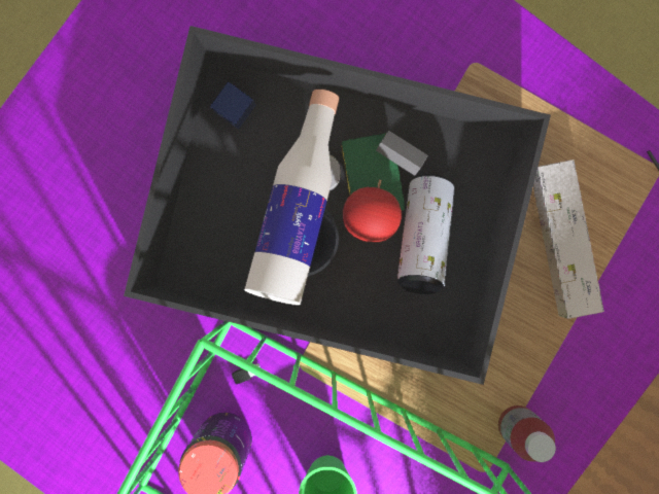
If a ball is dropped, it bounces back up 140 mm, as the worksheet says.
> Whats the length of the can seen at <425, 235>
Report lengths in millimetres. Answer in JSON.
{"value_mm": 139}
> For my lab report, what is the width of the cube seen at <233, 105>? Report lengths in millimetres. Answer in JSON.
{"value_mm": 42}
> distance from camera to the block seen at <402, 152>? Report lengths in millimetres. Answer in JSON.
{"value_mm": 860}
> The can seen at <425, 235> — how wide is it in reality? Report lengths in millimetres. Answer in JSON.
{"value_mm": 51}
